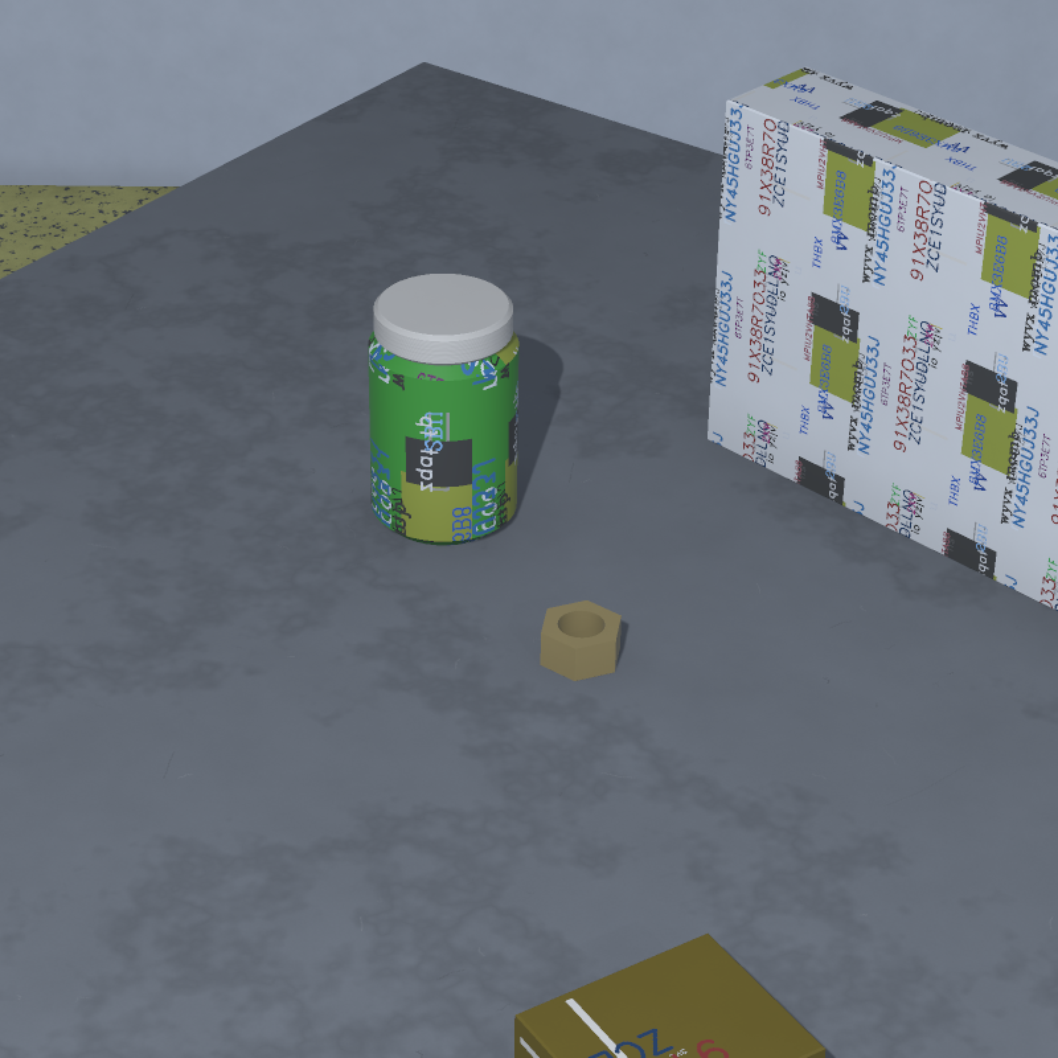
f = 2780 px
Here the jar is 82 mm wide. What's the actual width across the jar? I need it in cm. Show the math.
True size = 8.2 cm (from the question)
So the width is 8.2 cm.
